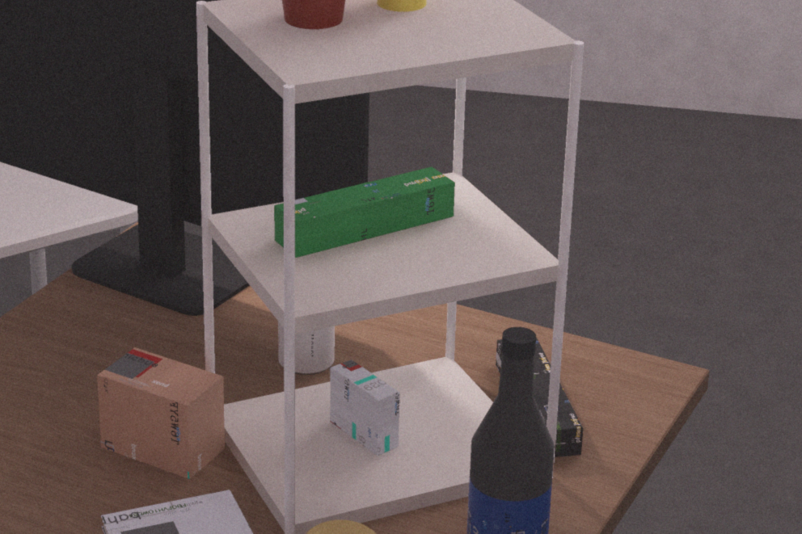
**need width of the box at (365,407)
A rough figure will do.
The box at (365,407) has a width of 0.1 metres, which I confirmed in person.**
0.1 metres

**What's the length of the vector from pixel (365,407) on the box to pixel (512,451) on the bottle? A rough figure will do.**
0.4 metres

